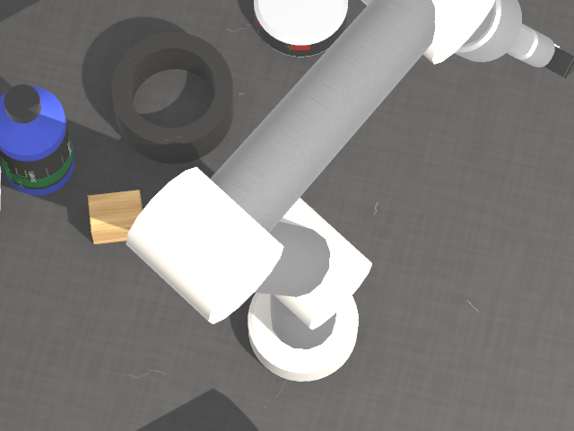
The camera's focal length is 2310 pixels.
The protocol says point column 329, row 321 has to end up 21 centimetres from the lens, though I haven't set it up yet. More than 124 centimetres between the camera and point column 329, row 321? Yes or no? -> yes
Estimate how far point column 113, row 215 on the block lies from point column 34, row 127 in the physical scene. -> around 11 centimetres
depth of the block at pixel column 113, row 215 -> around 200 centimetres
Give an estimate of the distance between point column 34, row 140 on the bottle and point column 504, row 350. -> around 44 centimetres
